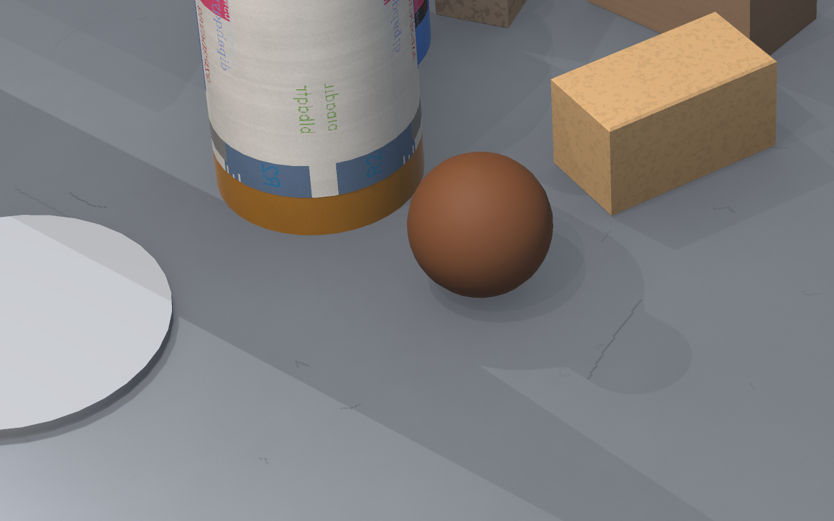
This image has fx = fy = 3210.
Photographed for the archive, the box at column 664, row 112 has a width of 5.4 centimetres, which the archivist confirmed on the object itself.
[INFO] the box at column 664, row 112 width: 5.4 centimetres
